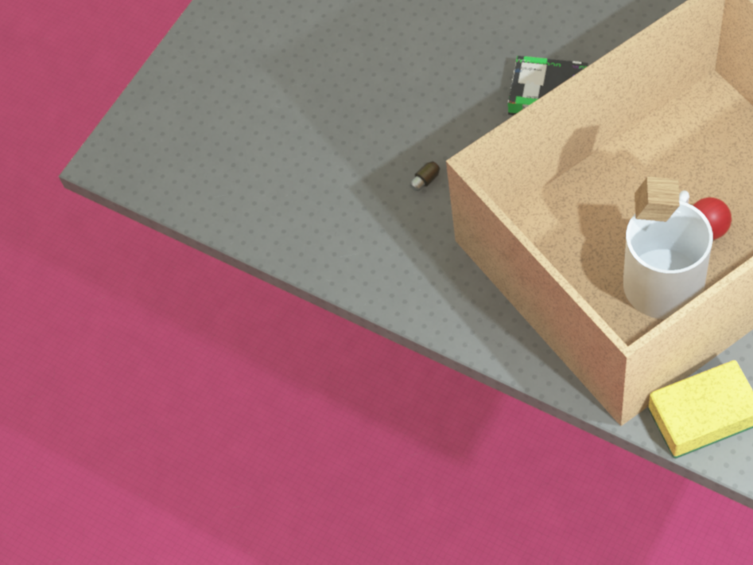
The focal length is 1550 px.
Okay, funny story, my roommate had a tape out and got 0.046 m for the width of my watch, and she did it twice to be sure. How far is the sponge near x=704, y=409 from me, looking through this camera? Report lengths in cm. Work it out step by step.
True span ≈ 7.3 cm
Opposite edges: (692, 376), (718, 441)
Span in the image = sqrt((718 - 692)^2 + (441 - 376)^2) = 70 px
Distance from the camera = focal length * true span / span in the image = 1550 * 7.3 / 70 = 161.6 cm
